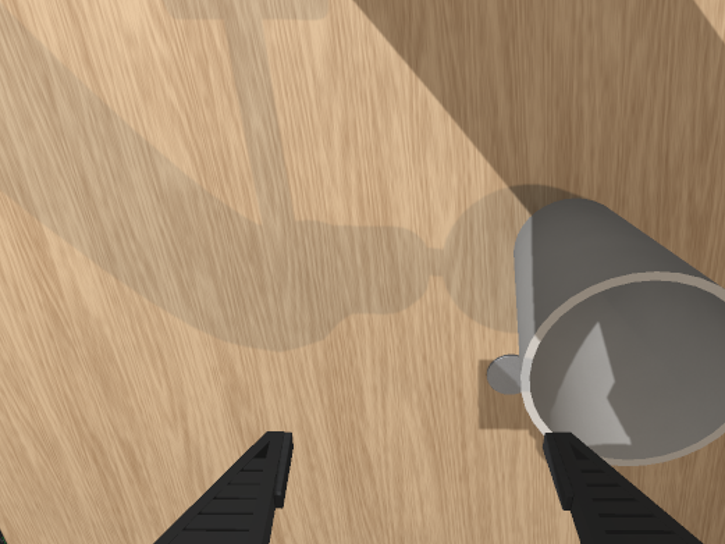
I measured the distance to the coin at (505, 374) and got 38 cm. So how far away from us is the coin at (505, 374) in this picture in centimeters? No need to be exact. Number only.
38
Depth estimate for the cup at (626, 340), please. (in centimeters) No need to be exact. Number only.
31
